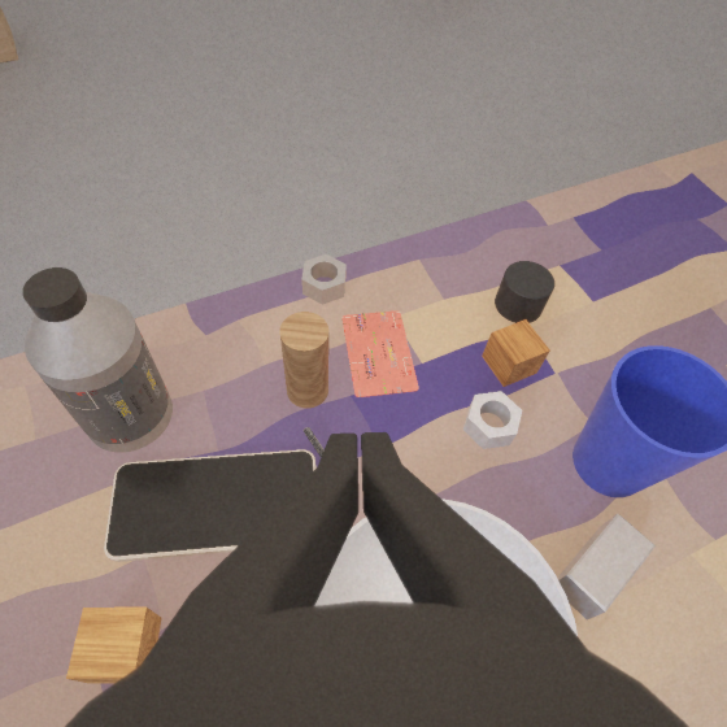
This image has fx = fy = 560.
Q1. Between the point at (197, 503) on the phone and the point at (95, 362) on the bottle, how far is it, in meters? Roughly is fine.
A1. ~0.12m

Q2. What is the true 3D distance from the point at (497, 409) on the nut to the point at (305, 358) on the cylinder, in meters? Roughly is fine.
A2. ~0.17m

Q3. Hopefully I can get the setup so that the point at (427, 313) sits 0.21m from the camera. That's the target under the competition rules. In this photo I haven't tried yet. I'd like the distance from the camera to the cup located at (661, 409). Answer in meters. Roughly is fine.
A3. ~0.41m

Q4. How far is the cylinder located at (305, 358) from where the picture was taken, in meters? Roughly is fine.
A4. ~0.39m

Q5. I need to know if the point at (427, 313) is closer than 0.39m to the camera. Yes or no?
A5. No

